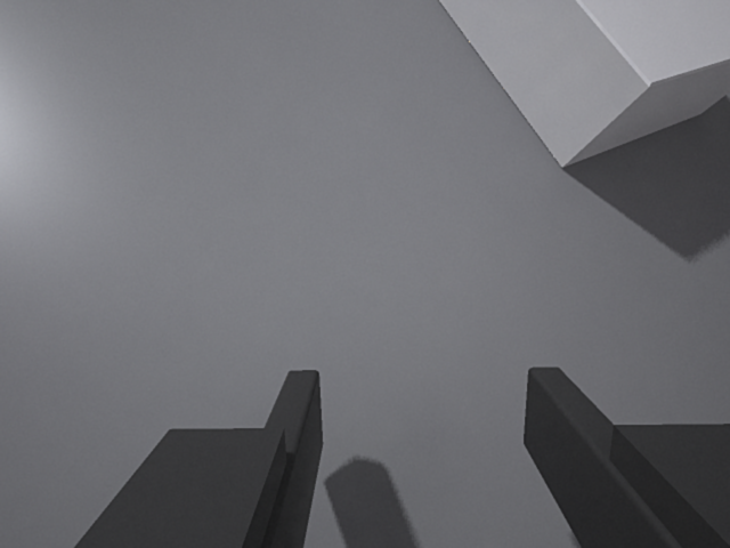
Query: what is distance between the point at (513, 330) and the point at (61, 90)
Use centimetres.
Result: approx. 15.9 centimetres
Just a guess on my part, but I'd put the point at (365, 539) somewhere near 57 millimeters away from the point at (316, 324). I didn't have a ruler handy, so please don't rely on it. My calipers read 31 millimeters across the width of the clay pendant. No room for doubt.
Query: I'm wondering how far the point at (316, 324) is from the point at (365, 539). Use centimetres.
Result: approx. 5.5 centimetres
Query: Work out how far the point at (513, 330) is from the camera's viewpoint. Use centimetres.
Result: approx. 13.7 centimetres
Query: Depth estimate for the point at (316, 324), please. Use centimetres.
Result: approx. 12.1 centimetres
